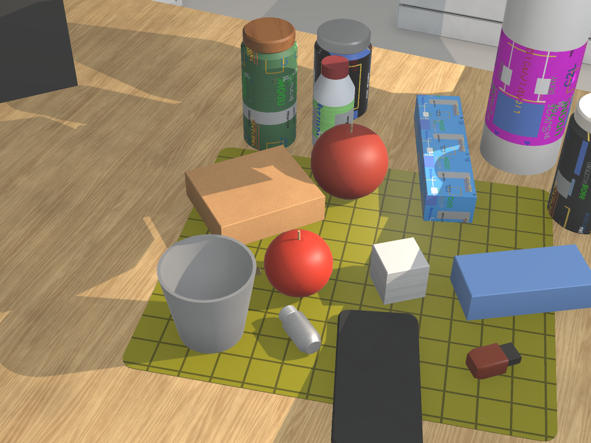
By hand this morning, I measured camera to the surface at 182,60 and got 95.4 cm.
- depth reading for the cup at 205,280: 65.4 cm
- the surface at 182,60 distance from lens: 95.4 cm
